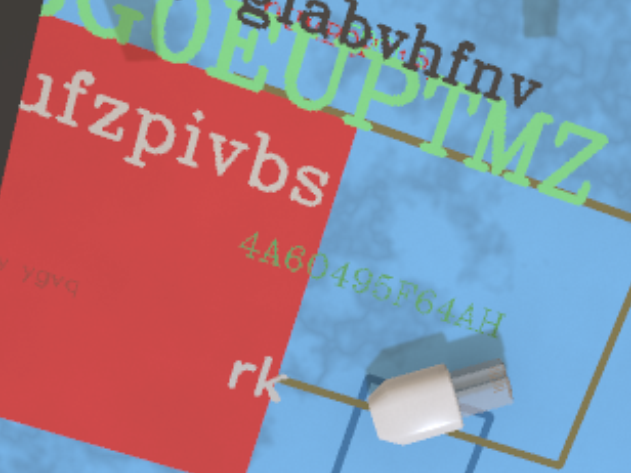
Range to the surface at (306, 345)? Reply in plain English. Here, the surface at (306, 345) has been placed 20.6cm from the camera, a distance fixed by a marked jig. 20.6cm from the camera.
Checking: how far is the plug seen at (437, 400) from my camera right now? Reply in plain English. 19.3cm from the camera.
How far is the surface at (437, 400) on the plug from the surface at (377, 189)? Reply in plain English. It comes to 5.9cm.
